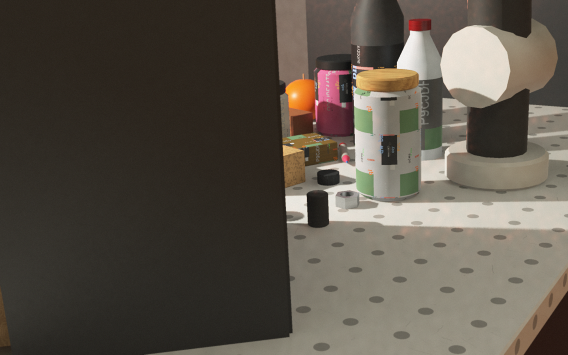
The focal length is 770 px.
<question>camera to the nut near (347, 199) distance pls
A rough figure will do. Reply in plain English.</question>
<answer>Its depth is about 35 inches.</answer>
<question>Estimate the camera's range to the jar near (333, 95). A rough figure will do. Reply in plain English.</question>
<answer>Depth: 47 inches.</answer>
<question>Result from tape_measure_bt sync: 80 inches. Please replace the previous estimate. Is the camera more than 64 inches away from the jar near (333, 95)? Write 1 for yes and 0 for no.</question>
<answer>1</answer>
